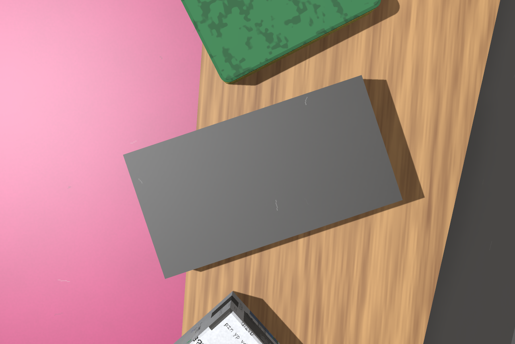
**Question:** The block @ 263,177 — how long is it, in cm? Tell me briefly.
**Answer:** Around 8 cm, longest side.

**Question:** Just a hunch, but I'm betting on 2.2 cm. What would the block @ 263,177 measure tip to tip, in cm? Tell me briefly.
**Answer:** 8 cm end to end.

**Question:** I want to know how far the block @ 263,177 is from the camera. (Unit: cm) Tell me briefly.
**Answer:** Maybe 37.4 cm.

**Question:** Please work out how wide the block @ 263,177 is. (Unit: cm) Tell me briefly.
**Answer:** My estimate is 4.2 cm.

